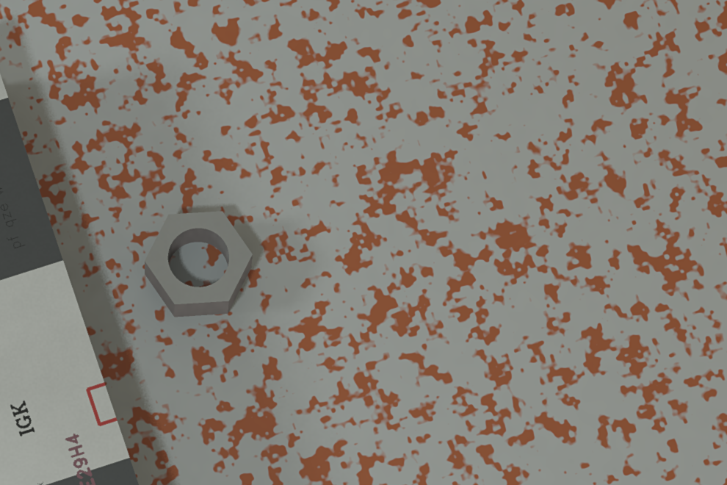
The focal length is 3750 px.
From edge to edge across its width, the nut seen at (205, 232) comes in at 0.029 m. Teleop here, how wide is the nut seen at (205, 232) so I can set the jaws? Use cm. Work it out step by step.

True size ≈ 2.9 cm (your figure)
There's nothing to calculate: the width is 2.9 cm.
